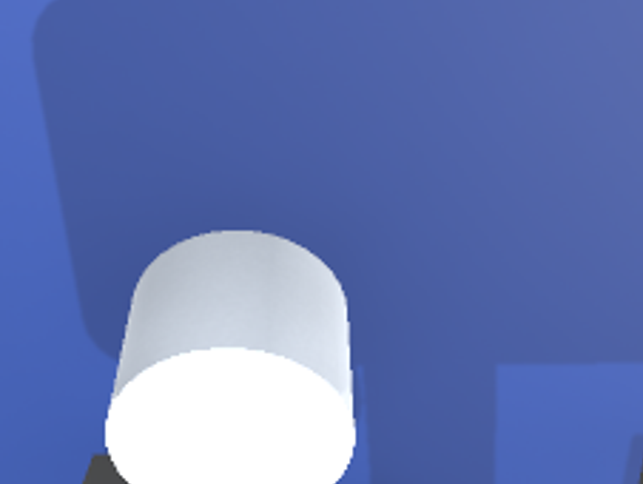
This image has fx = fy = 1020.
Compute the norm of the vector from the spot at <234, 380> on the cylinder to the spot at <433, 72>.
41 mm

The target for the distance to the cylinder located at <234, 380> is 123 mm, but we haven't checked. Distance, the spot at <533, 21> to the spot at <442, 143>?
18 mm

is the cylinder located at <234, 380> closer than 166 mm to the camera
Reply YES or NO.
YES

